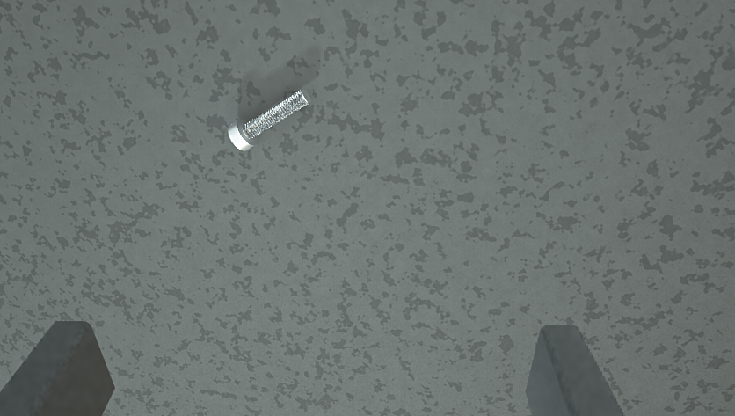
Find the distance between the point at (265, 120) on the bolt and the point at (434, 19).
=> It's about 7 cm.
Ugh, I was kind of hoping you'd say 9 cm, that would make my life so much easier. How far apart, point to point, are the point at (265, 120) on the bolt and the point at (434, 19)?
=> Close to 7 cm.
